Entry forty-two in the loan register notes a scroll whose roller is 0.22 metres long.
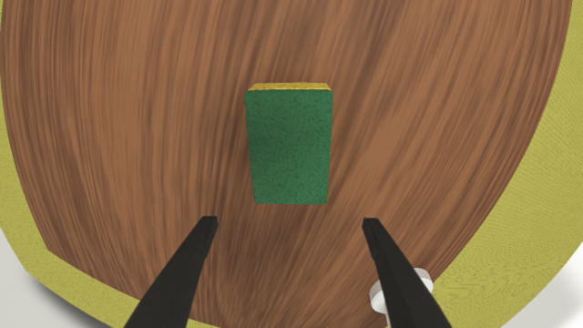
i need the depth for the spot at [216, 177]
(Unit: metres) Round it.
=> 0.23 metres
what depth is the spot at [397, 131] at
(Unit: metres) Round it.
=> 0.2 metres
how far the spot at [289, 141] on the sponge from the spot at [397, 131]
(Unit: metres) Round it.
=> 0.1 metres
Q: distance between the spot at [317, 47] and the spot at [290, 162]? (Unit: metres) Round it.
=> 0.09 metres
